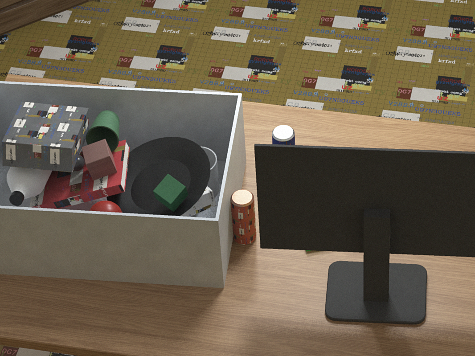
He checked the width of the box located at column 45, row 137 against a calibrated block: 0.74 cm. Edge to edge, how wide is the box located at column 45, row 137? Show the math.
0.74 cm can't be right, so I'll go by the picture.
Distance ≈ 375.5 cm
Edges: (6, 133), (84, 140)
Apparent size = √((84 − 6)² + (140 − 133)²) = 78 px
Focal length ≈ 1670 px
True size = distance × apparent size / focal length = 375.5 × 78 / 1670 = 17.5 cm
